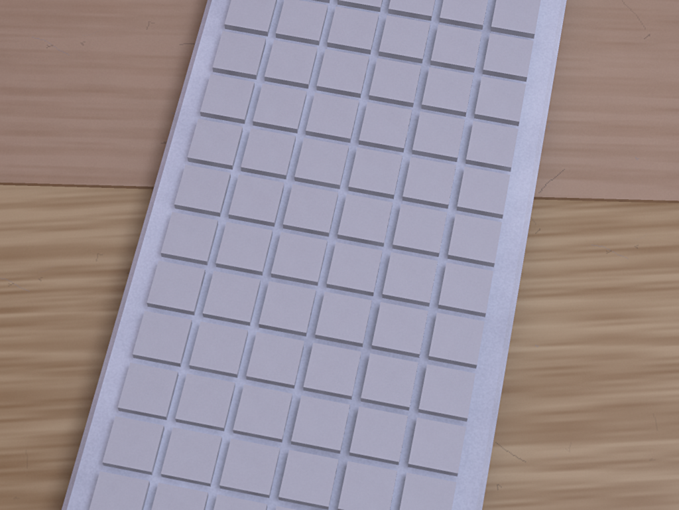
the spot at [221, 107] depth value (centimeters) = 58.8
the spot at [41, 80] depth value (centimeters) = 61.2
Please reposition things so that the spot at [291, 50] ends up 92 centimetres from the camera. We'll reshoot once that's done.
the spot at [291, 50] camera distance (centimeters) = 59.9
